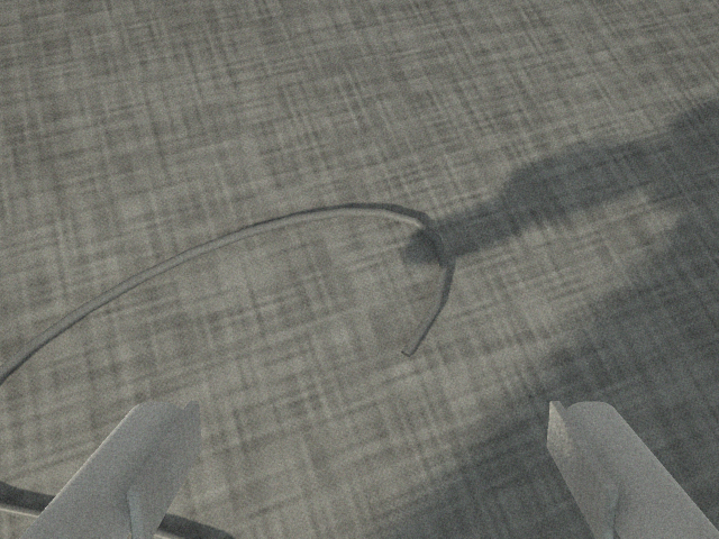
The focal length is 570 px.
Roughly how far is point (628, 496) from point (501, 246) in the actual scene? Straight-line distance, point (628, 496) to point (501, 246): 127 millimeters.
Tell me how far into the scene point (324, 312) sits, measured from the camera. Point (324, 312) is at a depth of 195 millimeters.
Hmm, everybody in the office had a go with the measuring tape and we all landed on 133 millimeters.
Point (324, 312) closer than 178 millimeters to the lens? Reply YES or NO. YES
